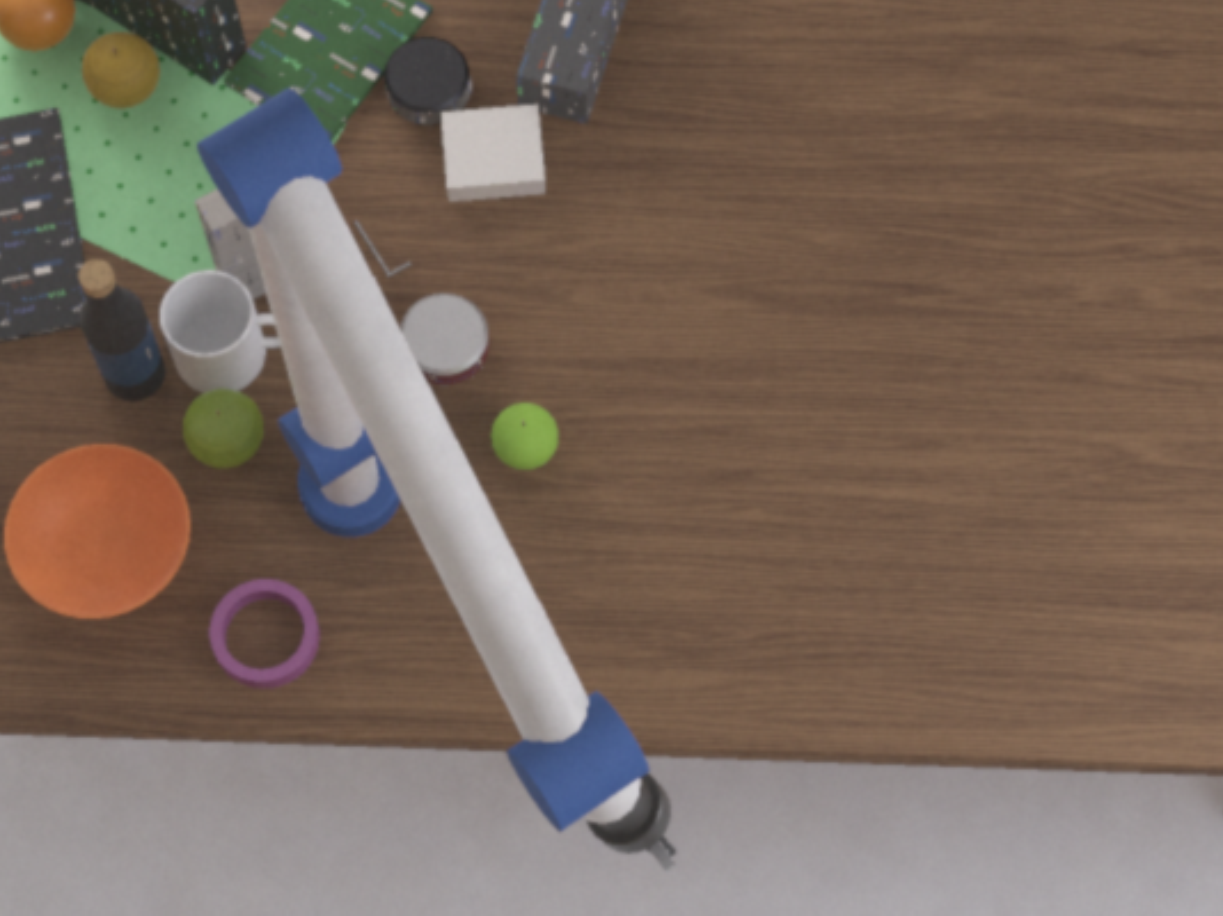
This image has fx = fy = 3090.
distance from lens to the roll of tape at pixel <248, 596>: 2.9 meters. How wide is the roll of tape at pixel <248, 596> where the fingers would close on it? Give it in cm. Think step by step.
Depth ~ 290.0 cm (from the question)
Opposite edges: (211, 634), (317, 634)
Size in pixels = 317 - 211 = 106 px
Physical size = depth * size in pixels / focal length = 290.0 * 106 / 3090 = 9.9 cm
